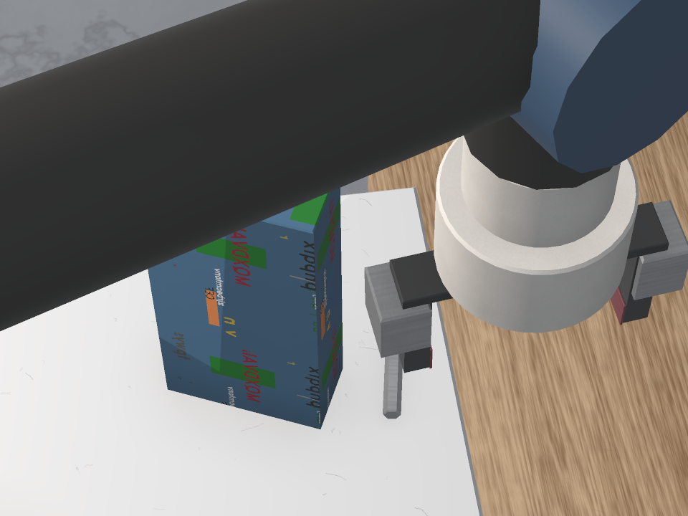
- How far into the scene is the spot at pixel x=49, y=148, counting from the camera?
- Roughly 18.4 inches.
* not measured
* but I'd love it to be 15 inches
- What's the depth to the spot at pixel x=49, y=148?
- Roughly 18.4 inches.
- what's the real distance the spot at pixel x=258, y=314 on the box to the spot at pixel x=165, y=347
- Roughly 2.9 inches.
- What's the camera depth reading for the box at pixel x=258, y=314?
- Roughly 34.3 inches.
